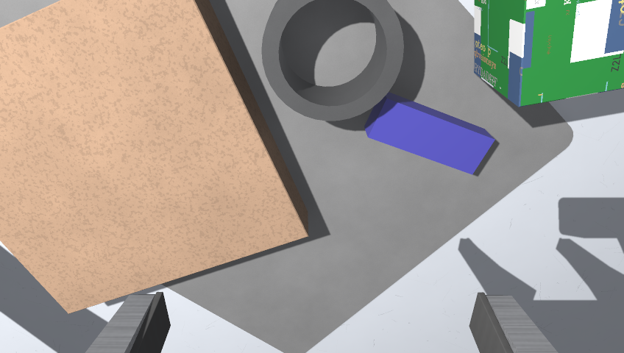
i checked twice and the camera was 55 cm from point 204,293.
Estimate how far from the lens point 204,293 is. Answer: 55 cm.
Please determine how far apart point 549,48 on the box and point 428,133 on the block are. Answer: 13.3 cm.
